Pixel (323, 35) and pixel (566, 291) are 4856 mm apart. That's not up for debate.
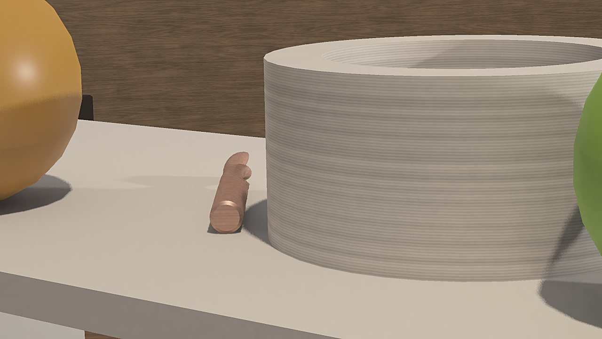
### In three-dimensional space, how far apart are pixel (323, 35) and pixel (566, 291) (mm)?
4856 mm

